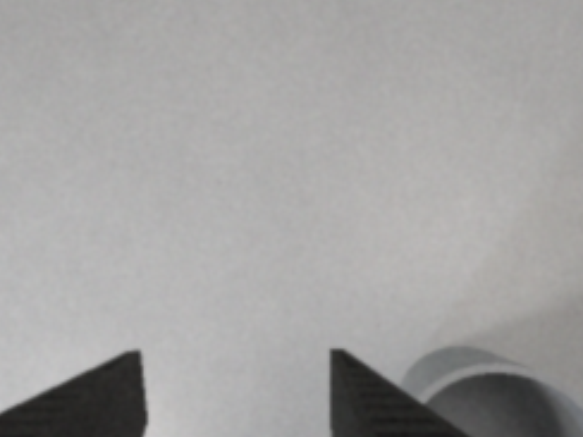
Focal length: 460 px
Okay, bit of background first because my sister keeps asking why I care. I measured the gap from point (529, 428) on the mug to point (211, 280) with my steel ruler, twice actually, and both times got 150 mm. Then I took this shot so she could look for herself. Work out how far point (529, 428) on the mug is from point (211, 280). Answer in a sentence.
From point (529, 428) on the mug to point (211, 280) it is 150 mm.

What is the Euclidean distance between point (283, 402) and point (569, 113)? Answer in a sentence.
The vector from point (283, 402) to point (569, 113) has a length of 178 mm.

